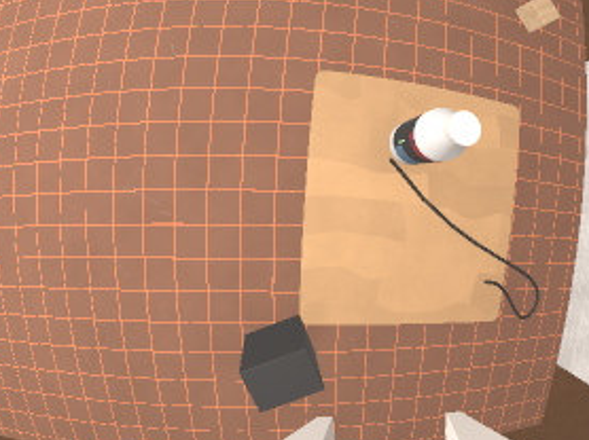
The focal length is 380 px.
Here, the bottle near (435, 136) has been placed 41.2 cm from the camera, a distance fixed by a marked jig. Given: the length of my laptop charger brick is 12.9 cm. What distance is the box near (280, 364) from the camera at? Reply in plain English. The camera is separated from the box near (280, 364) by 44.2 cm.
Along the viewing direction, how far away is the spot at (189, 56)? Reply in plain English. Measured from the camera, the spot at (189, 56) is 53.3 cm away.
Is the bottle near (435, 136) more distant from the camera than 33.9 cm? yes
